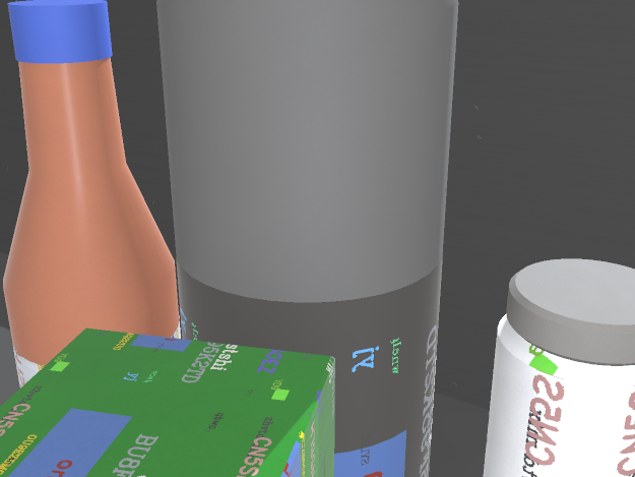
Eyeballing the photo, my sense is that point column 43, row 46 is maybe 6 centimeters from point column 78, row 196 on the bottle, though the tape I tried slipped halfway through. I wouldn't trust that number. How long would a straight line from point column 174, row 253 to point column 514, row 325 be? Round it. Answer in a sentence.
I get 66 centimeters.
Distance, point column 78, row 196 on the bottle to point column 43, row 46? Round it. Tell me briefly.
Around 5 centimeters.
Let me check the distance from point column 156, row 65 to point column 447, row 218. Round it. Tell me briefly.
~36 centimeters
